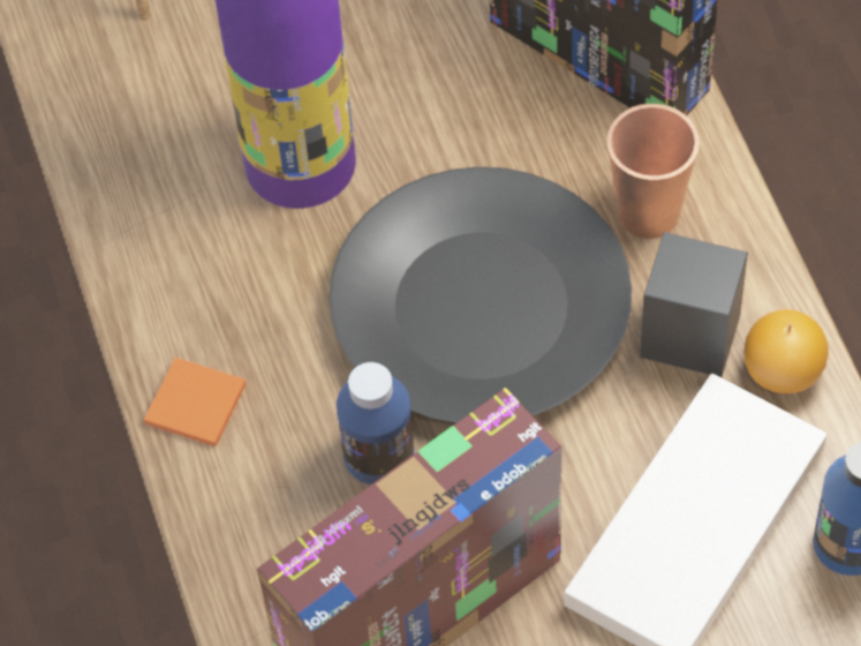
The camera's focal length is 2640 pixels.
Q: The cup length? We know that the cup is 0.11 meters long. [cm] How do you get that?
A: Actual size ≈ 11.0 cm, as given
So the length is 11.0 cm.
